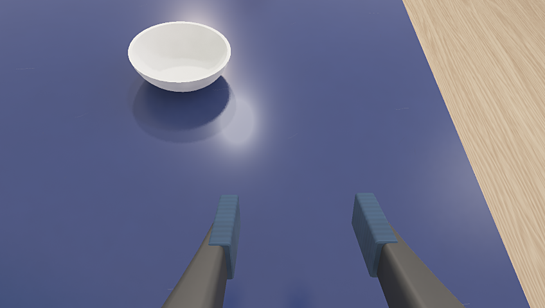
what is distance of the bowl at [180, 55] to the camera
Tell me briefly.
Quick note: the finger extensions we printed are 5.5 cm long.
Roughly 30.5 cm from the viewpoint.
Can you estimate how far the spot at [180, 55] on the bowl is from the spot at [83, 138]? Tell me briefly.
The distance is about 12.1 cm.
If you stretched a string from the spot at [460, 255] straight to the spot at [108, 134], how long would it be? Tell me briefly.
Somewhere around 27.7 cm.
